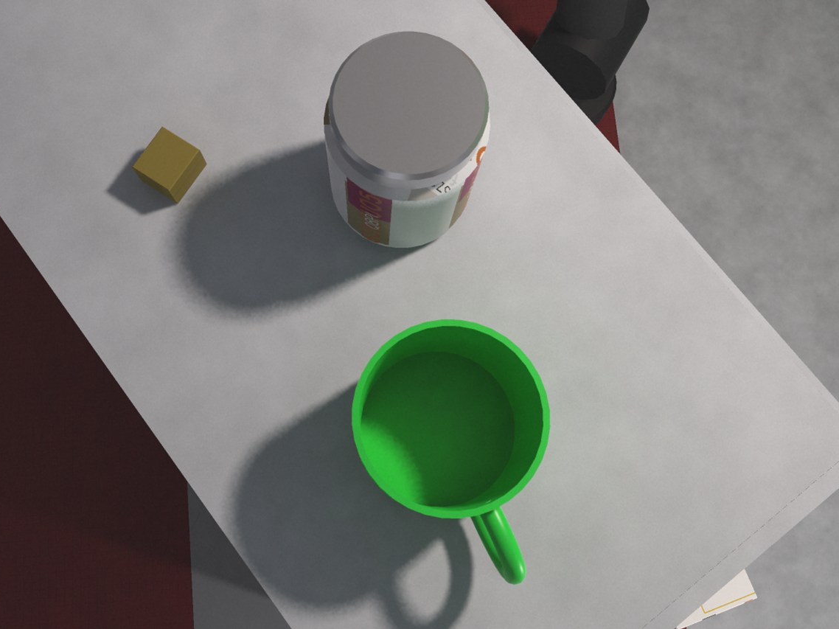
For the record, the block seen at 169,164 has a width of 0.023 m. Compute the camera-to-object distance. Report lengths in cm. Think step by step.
True size = 2.3 cm (your figure)
Endpoints: (146, 147), (193, 182)
Size in the image = √((193 − 146)² + (182 − 147)²) = 59 px
Focal length ≈ 830 px
Distance = focal length × true size ÷ size in the image = 830 × 2.3 ÷ 59 = 32.4 cm
